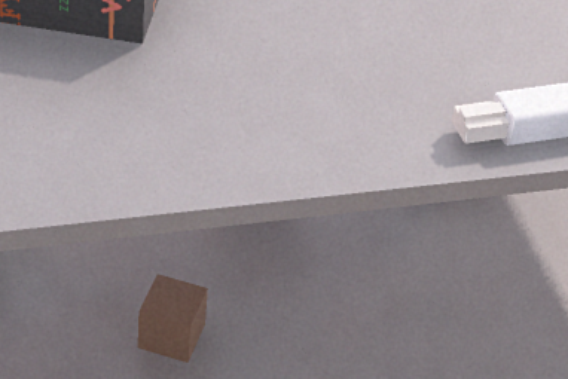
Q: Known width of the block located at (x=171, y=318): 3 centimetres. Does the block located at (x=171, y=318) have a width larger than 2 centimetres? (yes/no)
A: Yes.
